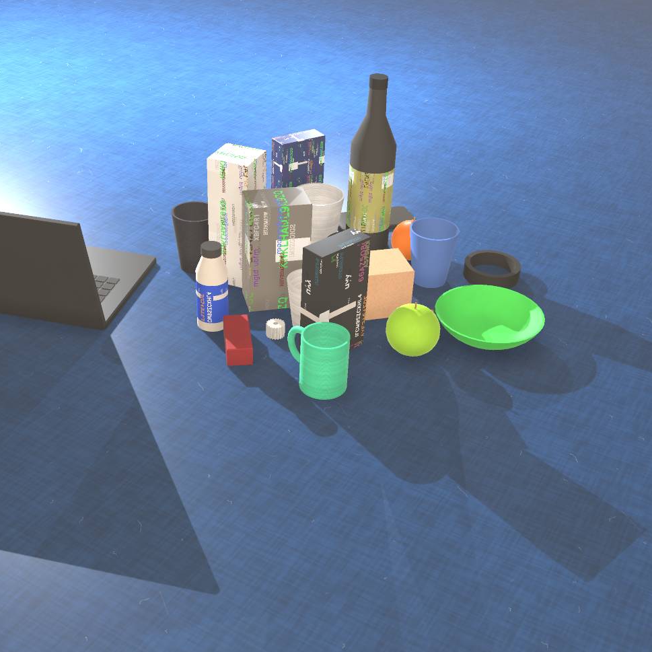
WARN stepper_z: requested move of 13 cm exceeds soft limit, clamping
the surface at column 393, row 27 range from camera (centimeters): 284.2
